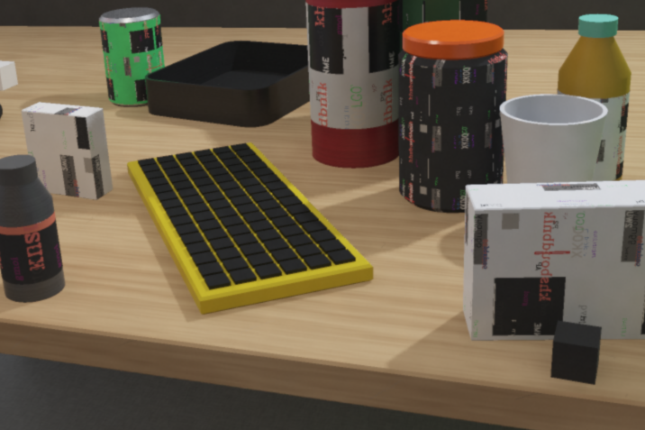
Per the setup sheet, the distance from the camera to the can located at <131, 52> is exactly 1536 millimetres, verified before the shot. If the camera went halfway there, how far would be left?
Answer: 768 millimetres
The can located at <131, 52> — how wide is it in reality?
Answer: 100 millimetres
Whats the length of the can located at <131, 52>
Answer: 167 millimetres
